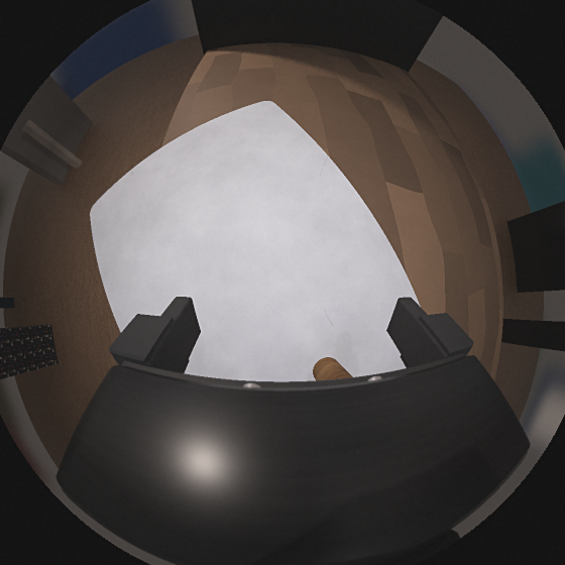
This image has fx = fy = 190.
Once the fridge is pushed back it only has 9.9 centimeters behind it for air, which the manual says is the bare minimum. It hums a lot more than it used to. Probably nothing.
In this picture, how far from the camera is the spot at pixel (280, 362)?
Around 14.8 centimeters

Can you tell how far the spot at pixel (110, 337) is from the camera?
Around 74.9 centimeters

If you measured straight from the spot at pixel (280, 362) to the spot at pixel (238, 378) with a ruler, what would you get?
Around 3.9 centimeters

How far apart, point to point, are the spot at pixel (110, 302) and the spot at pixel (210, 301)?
Around 11.8 centimeters

